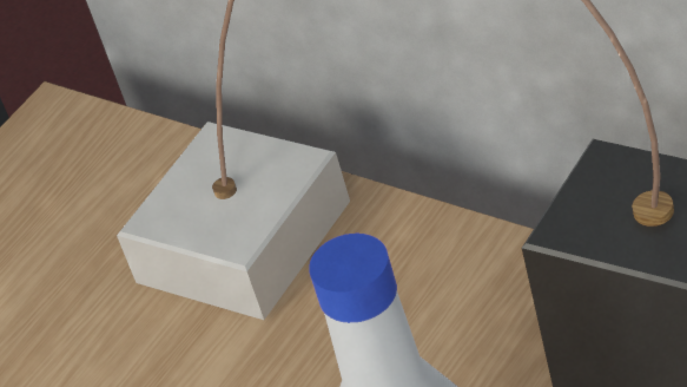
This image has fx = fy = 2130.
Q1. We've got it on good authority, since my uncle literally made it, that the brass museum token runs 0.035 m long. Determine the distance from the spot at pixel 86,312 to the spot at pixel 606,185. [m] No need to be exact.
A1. around 0.34 m

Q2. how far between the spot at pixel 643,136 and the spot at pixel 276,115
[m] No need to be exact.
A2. around 0.29 m

